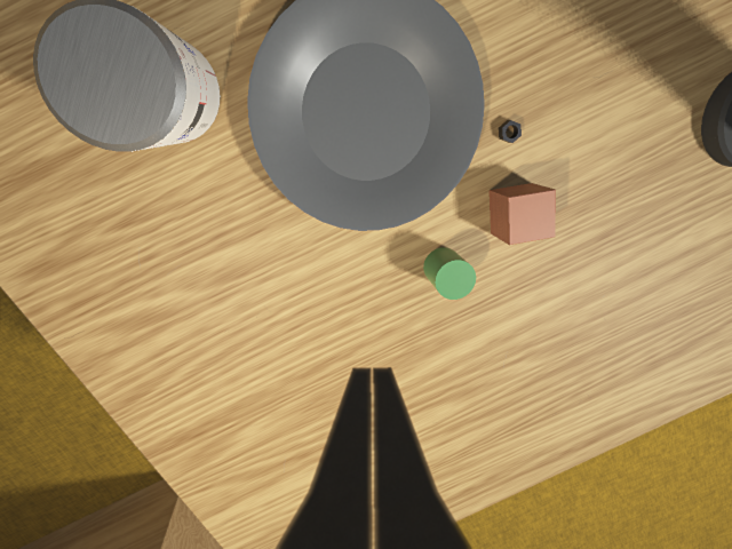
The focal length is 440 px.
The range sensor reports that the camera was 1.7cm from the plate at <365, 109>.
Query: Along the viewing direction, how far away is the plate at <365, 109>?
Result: 1.7cm can't be right. It looks like about 34.9cm.
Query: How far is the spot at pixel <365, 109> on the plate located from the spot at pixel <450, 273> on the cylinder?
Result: About 14.8cm, straight-line.
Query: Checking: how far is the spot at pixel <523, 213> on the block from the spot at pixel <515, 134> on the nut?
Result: They're about 7cm apart.
